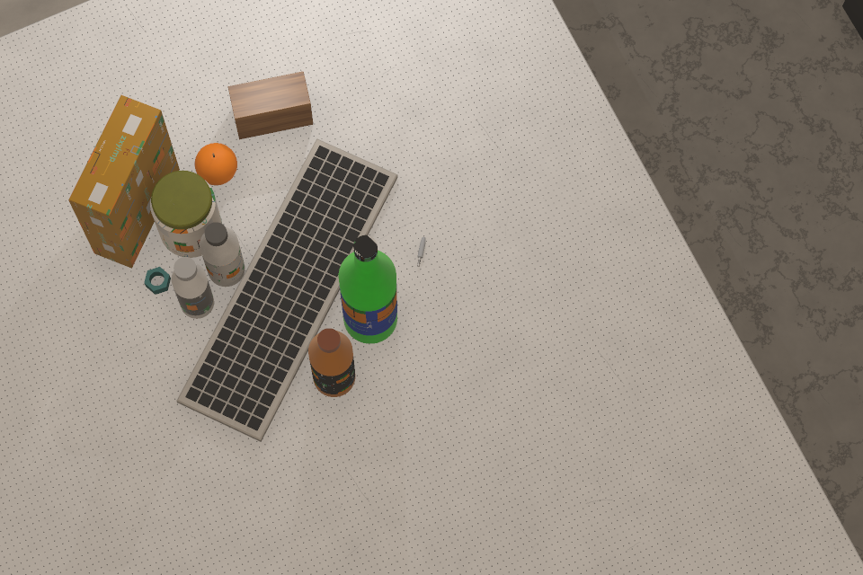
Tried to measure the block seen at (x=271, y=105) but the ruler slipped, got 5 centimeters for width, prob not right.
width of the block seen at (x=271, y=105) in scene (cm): 11
